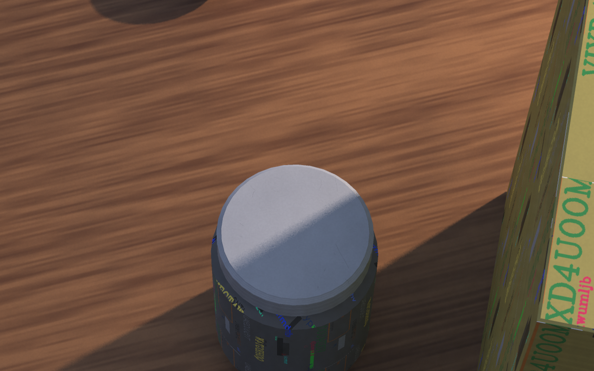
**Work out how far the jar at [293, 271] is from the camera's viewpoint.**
66.5 cm.

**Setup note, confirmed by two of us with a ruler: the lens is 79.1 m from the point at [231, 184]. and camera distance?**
Roughly 79.1 cm. The 79.1 m figure must have the wrong number or unit.

